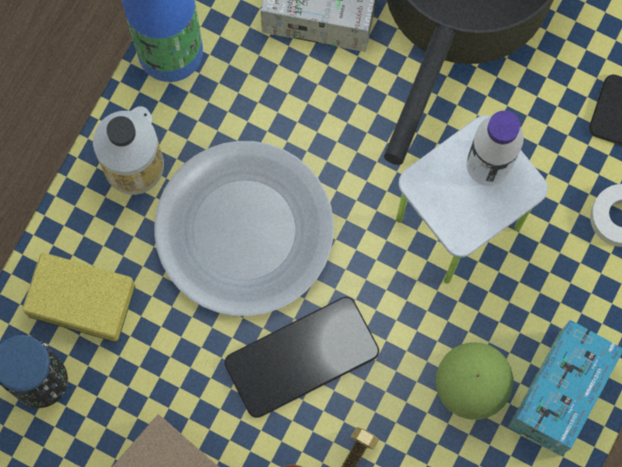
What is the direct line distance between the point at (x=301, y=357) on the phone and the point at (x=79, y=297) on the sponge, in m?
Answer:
about 0.25 metres
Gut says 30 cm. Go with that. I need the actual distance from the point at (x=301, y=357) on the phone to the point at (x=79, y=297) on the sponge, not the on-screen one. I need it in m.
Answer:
about 0.25 metres
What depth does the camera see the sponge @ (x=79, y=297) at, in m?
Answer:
about 1.86 metres
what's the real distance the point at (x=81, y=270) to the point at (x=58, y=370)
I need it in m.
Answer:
about 0.13 metres
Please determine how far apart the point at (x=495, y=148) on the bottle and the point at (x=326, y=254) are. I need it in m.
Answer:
about 0.32 metres
